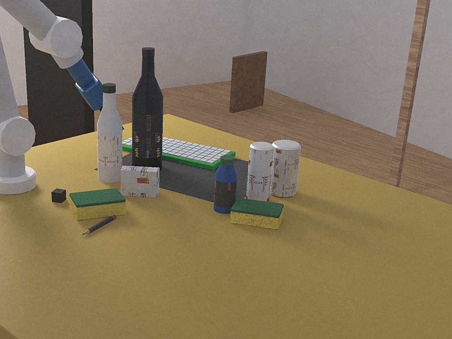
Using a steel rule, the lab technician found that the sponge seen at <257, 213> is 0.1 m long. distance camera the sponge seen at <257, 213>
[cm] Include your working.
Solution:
Physical size = 10.0 cm, as given
Edges: (230, 209), (282, 217)
Size in pixels = √((282 − 230)² + (217 − 209)²) = 53 px
Focal length ≈ 720 px
Distance = focal length × physical size ÷ size in pixels = 720 × 10.0 ÷ 53 = 135.8 cm
